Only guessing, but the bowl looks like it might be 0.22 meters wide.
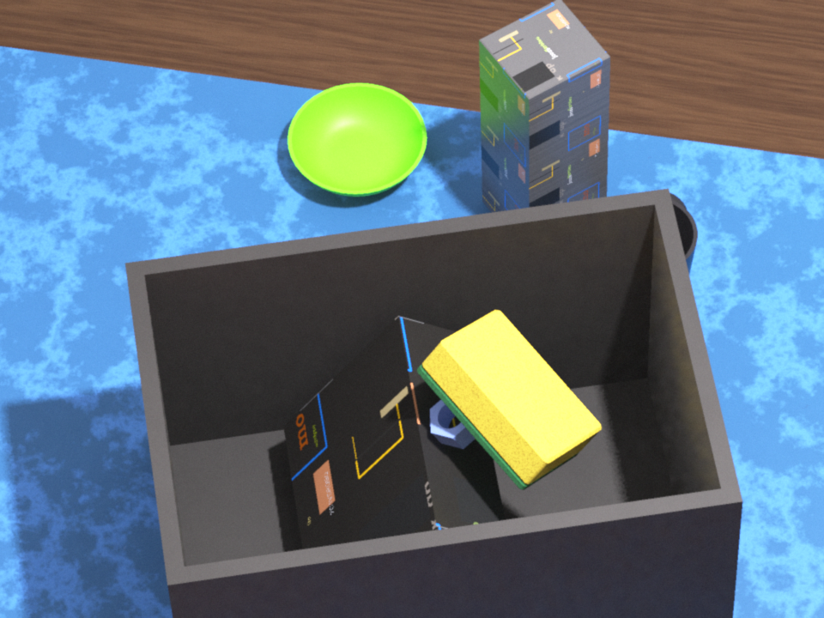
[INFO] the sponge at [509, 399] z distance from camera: 2.54 meters.
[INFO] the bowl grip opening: 0.11 meters.
